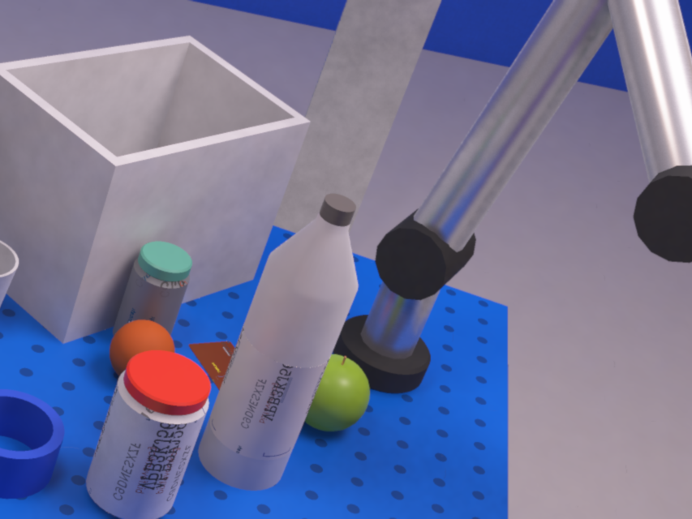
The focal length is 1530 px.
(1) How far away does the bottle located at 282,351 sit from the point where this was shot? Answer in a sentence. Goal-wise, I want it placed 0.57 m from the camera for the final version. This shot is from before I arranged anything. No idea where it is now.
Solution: The bottle located at 282,351 is at a depth of 1.41 m.
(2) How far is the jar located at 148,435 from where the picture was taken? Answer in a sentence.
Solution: The depth of the jar located at 148,435 is 1.35 m.
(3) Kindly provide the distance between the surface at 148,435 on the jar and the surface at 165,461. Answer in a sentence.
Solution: Between the surface at 148,435 on the jar and the surface at 165,461, the distance is 0.03 m.
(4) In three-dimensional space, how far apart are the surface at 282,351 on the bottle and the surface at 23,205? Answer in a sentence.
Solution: A string stretched from the surface at 282,351 on the bottle to the surface at 23,205 would measure 0.36 m.
